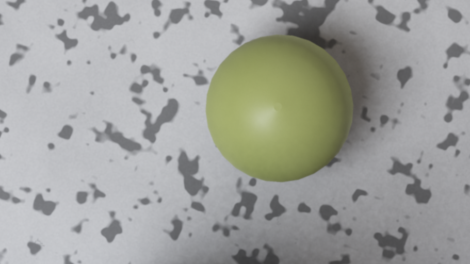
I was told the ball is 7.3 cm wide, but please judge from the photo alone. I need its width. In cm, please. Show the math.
Depth ≈ 30.7 cm
Opposite edges: (211, 135), (347, 81)
Size in pixels = √((347 − 211)² + (135 − 81)²) = 146 px
Focal length ≈ 1110 px
True size = depth × size in pixels ÷ focal length = 30.7 × 146 ÷ 1110 = 4.0 cm
